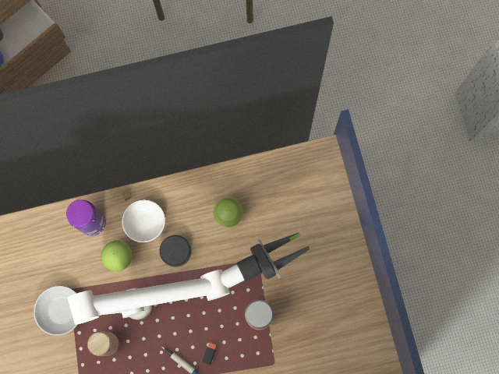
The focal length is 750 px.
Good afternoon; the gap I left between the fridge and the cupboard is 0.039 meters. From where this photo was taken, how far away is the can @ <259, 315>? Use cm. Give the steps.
Real span ≈ 7.2 cm
Edge pixels: (245, 315), (273, 315)
Span in the image = 273 − 245 = 28 px
Distance from the camera = focal length × real span ÷ span in the image = 750 × 7.2 ÷ 28 = 192.9 cm
